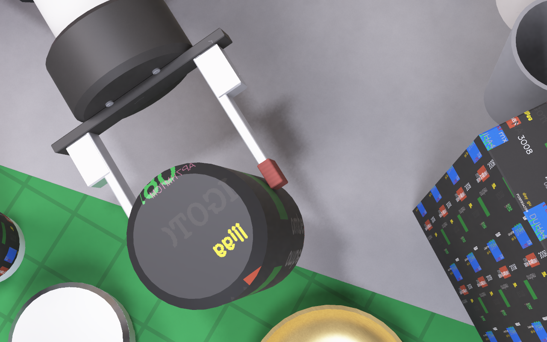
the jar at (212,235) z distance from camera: 40.6 centimetres.
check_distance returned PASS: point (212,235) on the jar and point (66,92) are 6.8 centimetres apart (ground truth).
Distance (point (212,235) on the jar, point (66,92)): 6.8 centimetres.
